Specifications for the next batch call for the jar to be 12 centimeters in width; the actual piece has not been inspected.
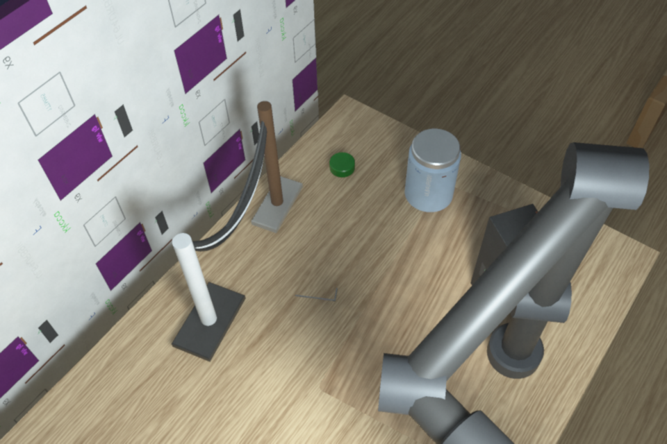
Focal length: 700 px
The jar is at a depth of 119 centimeters.
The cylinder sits 134 centimeters from the camera.
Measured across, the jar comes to 9 centimeters.
